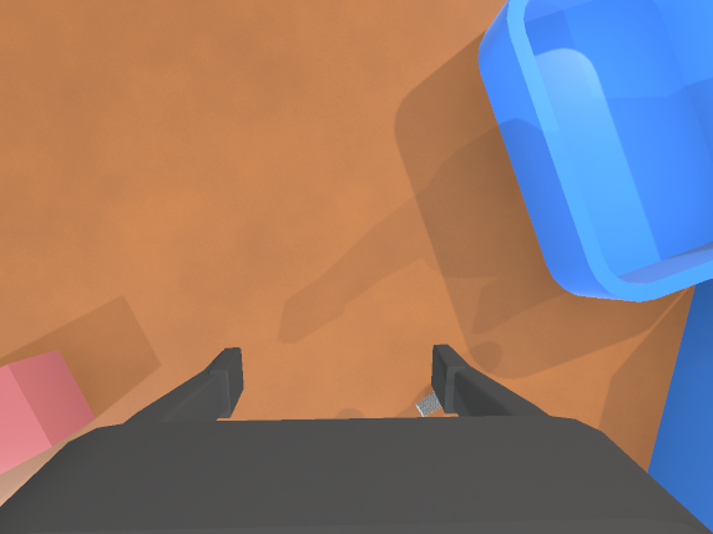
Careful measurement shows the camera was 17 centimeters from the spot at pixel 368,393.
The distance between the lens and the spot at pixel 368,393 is 17 centimeters.
